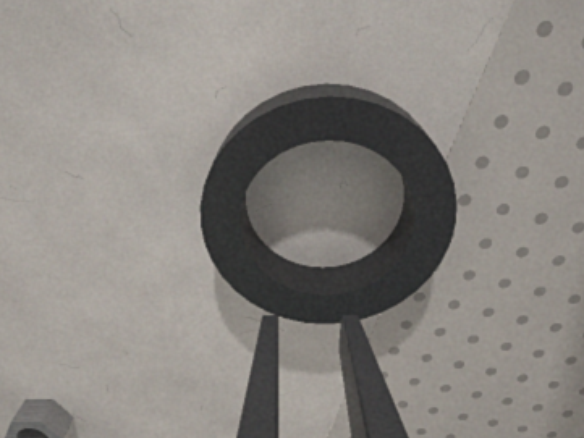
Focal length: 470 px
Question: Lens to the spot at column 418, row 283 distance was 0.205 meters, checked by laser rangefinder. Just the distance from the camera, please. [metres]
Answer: 0.205 meters

